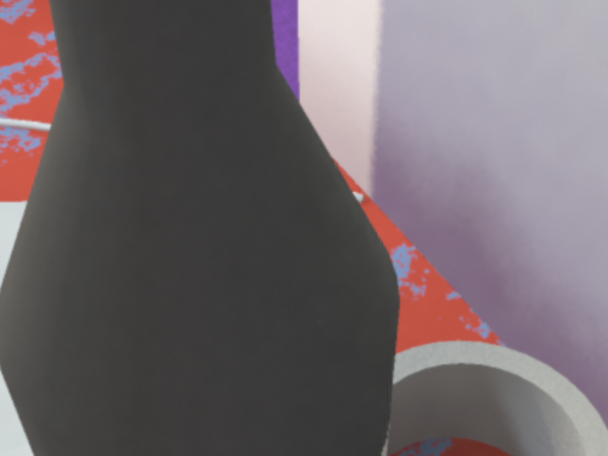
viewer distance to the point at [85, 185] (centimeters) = 14.8
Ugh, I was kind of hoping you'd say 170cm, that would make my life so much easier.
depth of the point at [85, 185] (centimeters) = 14.8
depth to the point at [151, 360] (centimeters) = 15.5
